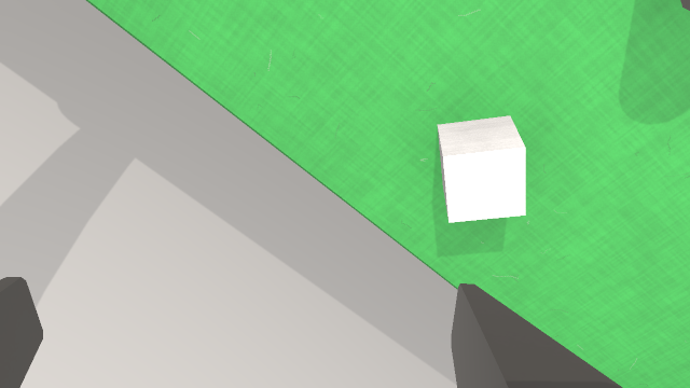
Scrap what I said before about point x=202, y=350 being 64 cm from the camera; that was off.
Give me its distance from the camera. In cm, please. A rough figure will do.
47

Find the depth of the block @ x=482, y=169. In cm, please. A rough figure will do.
25

